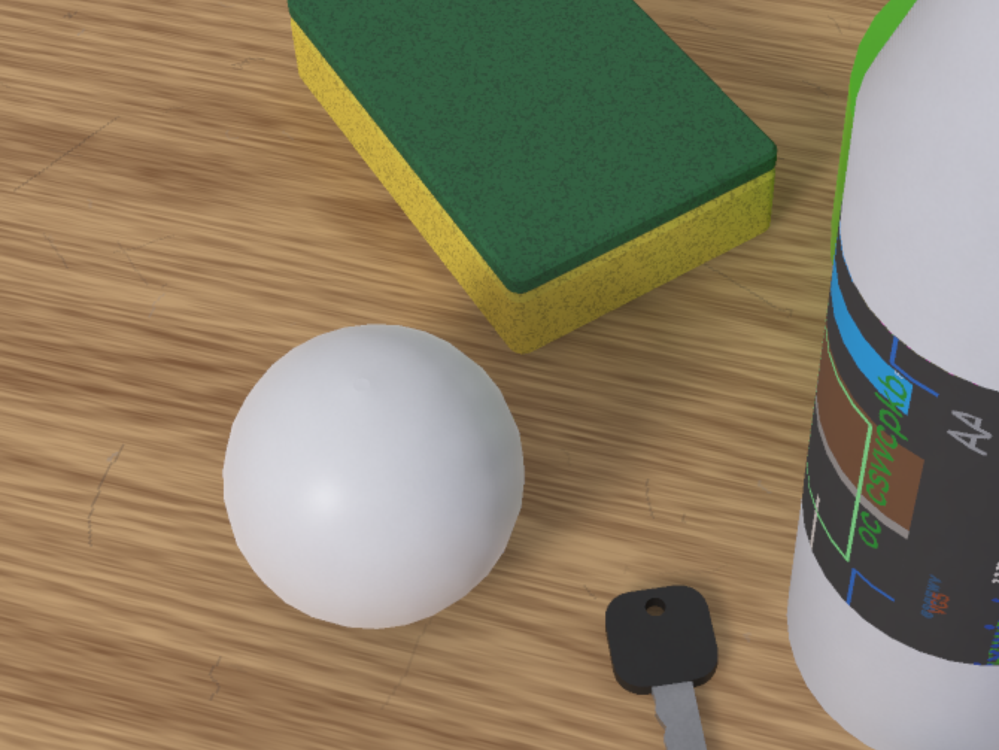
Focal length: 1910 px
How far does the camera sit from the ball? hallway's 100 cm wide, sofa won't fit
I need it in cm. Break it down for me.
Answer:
True span: about 5.5 cm
Endpoints: (224, 476), (524, 476)
Apparent span = 524 - 224 = 300 px
Depth = focal length * true span / apparent span = 1910 * 5.5 / 300 = 35.0 cm
